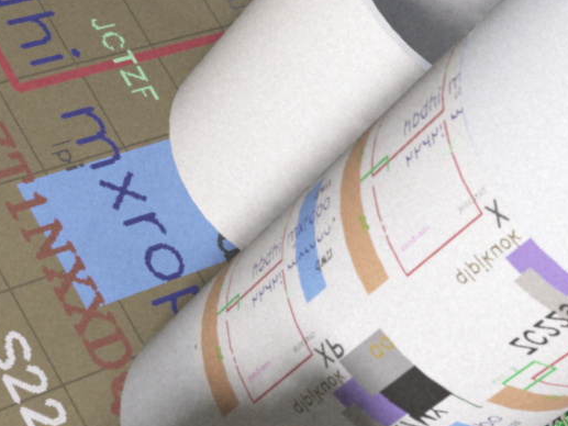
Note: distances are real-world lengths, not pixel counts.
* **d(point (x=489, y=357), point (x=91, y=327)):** 14 centimeters.
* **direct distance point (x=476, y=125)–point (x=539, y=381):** 6 centimeters.
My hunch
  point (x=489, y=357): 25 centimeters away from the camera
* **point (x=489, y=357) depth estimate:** 36 centimeters.
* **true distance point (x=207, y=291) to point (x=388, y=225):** 8 centimeters.
